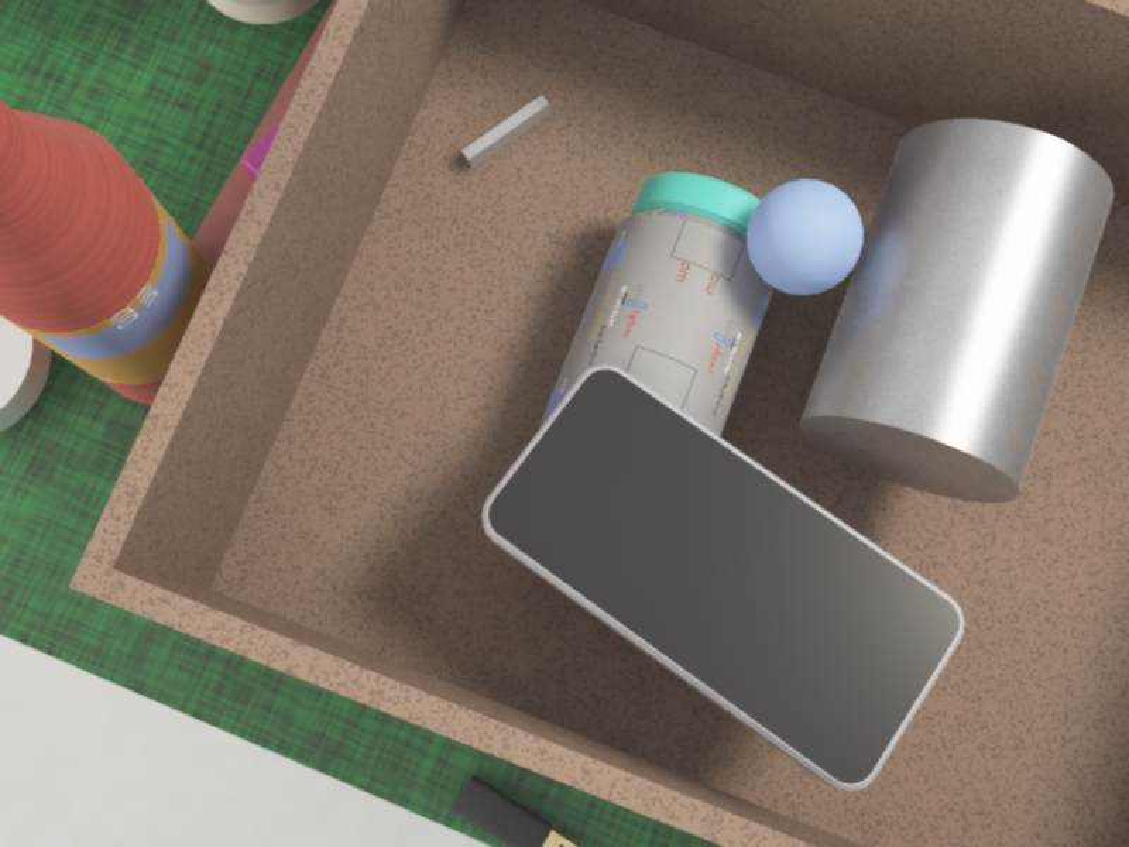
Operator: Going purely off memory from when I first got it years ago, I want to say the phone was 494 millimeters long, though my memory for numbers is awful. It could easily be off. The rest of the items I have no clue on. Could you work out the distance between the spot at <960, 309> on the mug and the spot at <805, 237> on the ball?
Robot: Around 56 millimeters
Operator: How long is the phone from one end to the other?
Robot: Around 151 millimeters
